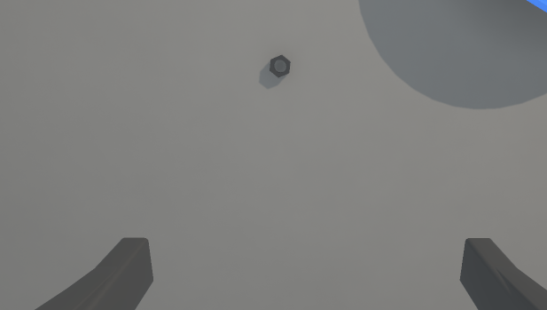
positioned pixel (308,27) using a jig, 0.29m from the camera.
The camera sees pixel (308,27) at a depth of 0.29m.
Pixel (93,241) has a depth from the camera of 0.371m.
